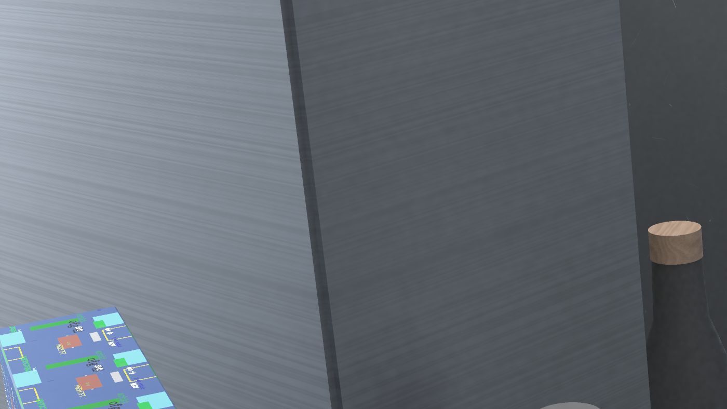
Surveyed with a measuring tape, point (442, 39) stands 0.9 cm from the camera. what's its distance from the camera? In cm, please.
About 77.2 cm, going by the photo. Is 0.9 cm a typo?
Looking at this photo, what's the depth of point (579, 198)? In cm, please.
83.9 cm
